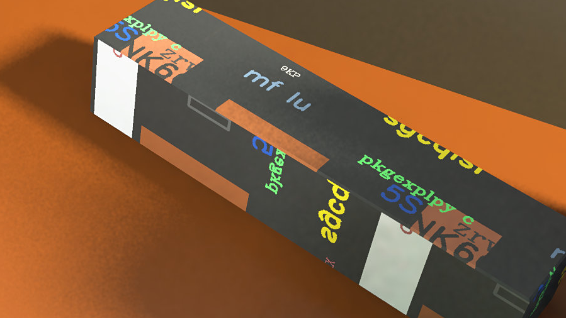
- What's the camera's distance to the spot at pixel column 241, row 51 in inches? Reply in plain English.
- The spot at pixel column 241, row 51 is at a depth of 17.5in.
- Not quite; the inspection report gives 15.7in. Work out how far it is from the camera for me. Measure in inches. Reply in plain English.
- The distance from the camera to the spot at pixel column 241, row 51 is 15.7in.
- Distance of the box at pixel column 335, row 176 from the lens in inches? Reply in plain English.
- The distance between the lens and the box at pixel column 335, row 176 is 14.1in.
